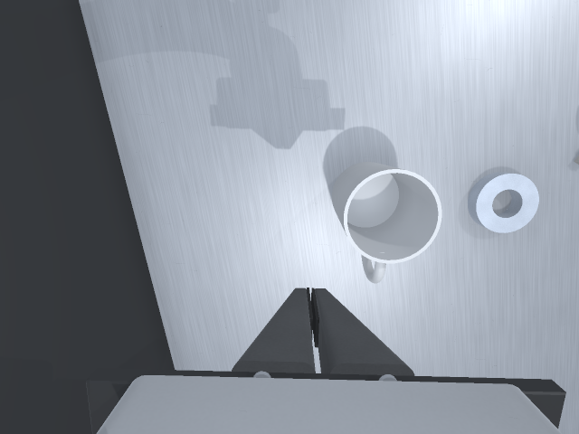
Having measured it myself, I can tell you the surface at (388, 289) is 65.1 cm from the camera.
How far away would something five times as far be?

It works out to 325.5 cm.

